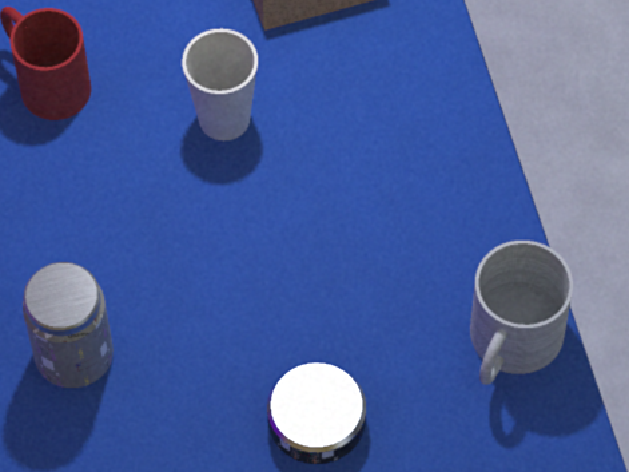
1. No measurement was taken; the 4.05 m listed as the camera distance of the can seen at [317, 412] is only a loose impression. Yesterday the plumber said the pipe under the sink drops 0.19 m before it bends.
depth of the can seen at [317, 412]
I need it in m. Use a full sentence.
Measured from the camera, the can seen at [317, 412] is 2.18 m away.
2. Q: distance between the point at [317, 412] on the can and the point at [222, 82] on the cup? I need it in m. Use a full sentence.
Taking depth into account, the point at [317, 412] on the can and the point at [222, 82] on the cup are 0.34 m apart.
